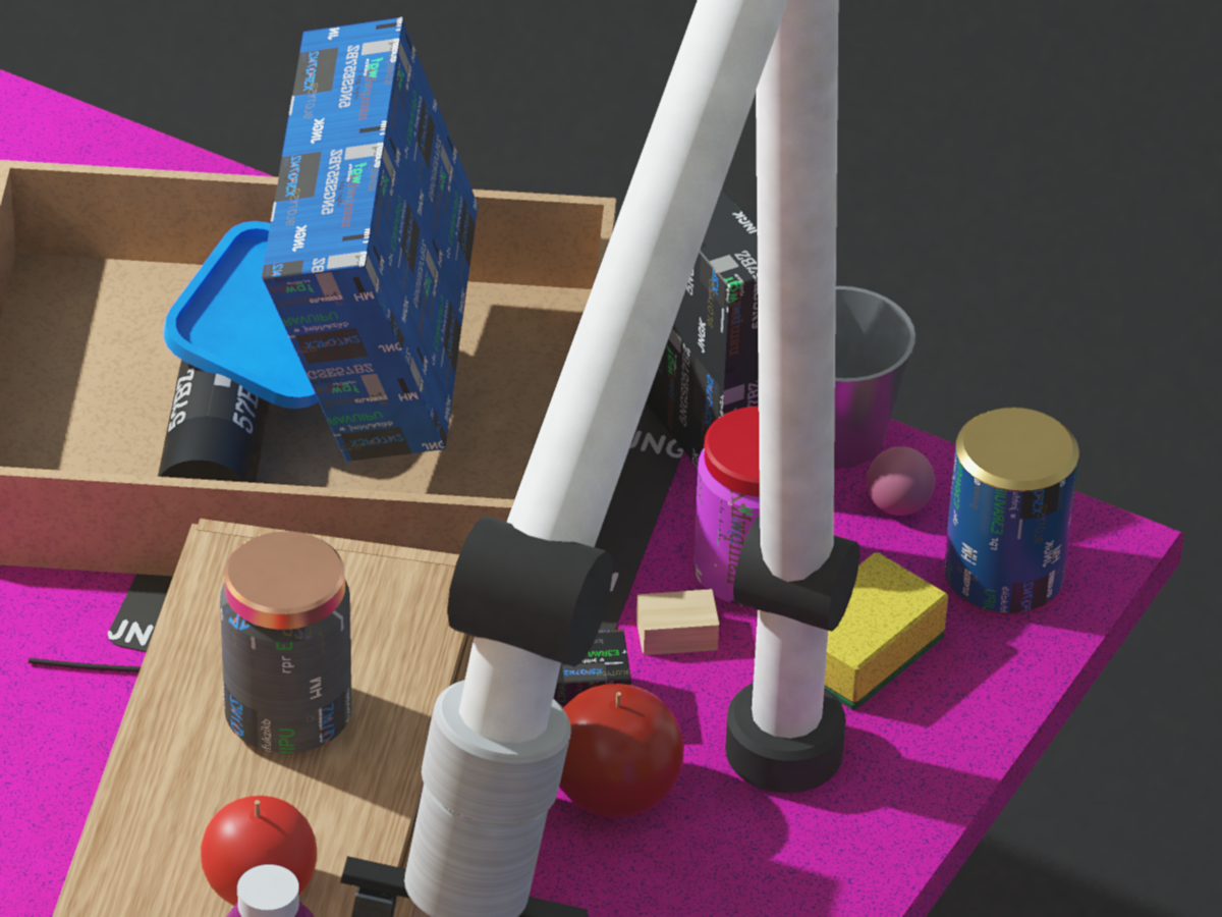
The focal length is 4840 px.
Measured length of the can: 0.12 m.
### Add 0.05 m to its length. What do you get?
0.17 m

